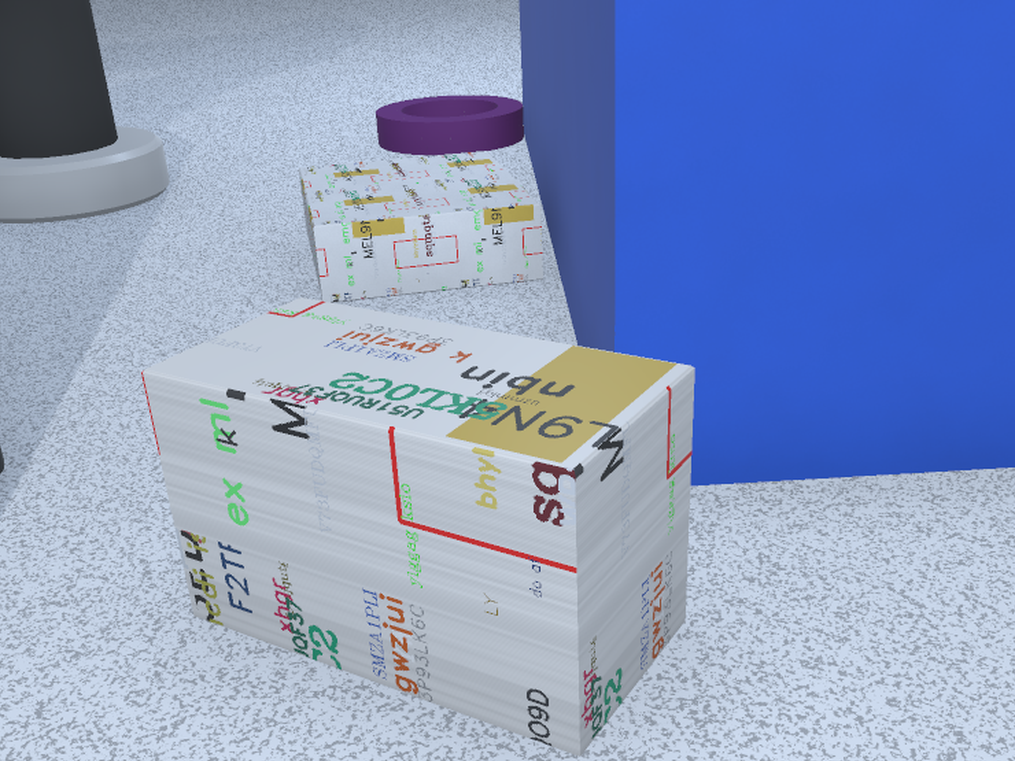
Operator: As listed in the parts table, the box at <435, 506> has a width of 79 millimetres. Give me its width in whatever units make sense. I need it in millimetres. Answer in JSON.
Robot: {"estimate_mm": 79}
